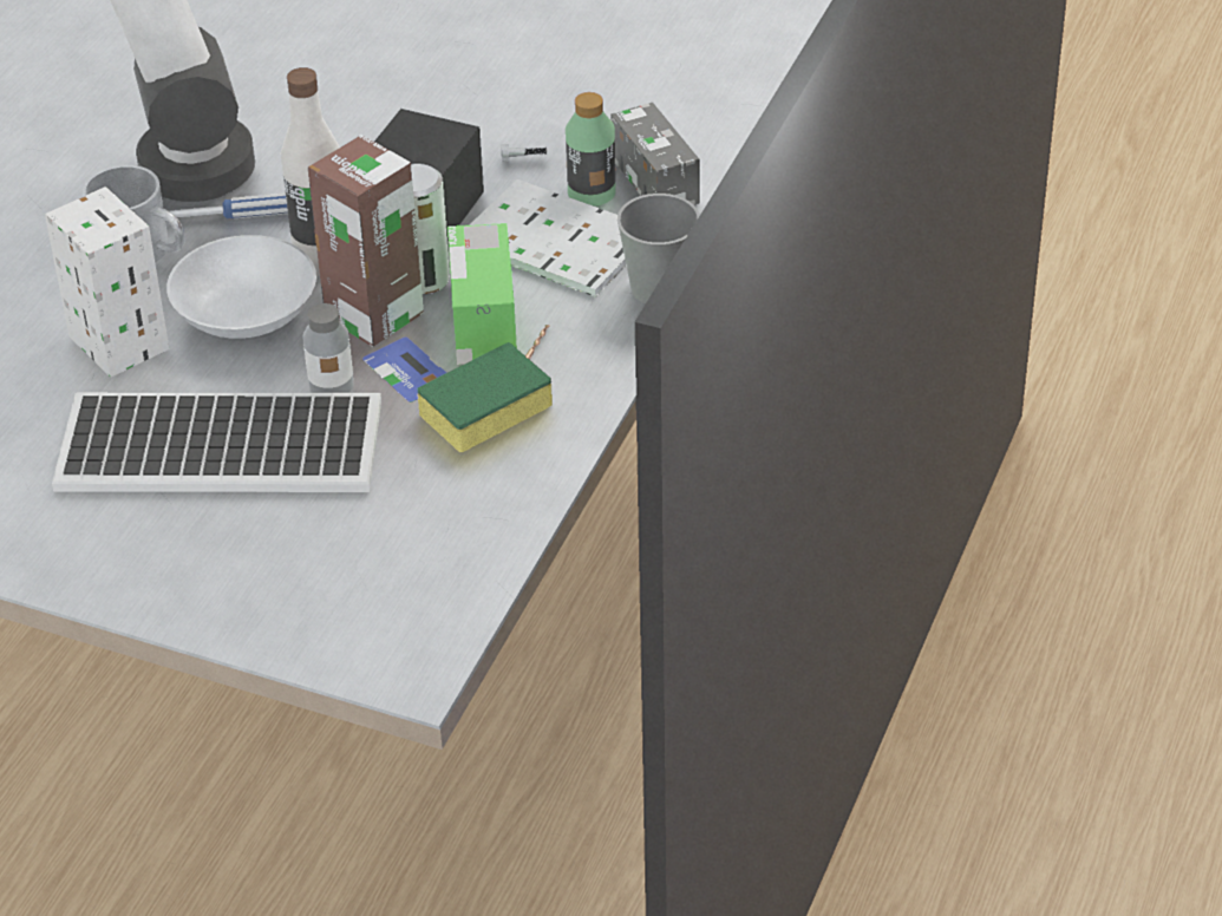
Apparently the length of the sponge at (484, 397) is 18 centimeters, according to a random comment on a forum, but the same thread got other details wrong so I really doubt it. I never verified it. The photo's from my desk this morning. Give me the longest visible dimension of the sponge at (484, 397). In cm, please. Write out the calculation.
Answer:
Distance ~ 263.5 cm
Edge pixels: (429, 424), (539, 369)
Apparent span = sqrt((539 - 429)**2 + (424 - 369)**2) = 123 px
Focal length ~ 2720 px
True span = distance * apparent span / focal length = 263.5 * 123 / 2720 = 11.9 cm
